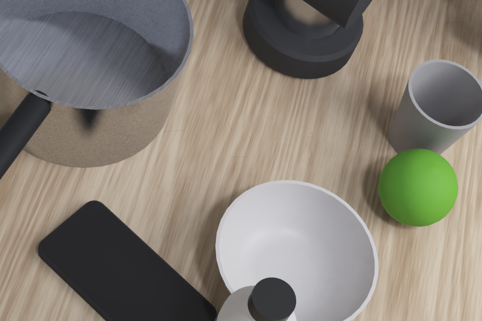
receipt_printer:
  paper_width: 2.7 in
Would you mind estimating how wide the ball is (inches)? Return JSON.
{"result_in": 2.5}
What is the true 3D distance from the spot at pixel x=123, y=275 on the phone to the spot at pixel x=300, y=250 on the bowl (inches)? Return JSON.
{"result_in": 6}
